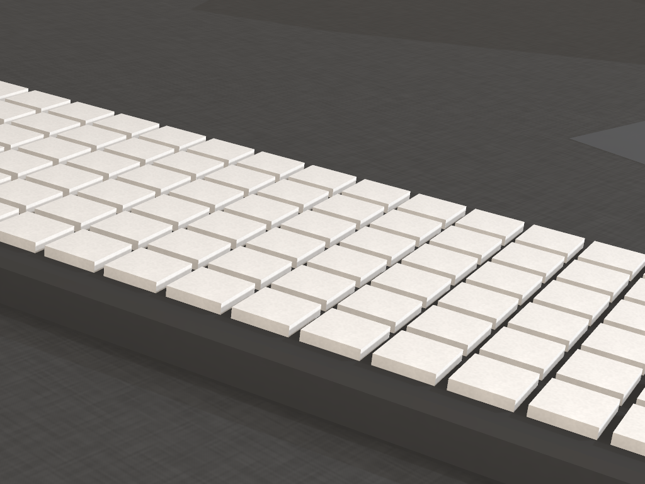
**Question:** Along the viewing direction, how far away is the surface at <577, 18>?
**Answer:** 79.9 centimeters

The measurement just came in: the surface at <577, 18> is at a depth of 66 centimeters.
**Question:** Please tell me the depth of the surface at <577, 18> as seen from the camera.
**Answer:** 66 centimeters

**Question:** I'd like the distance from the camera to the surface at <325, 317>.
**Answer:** 26.1 centimeters

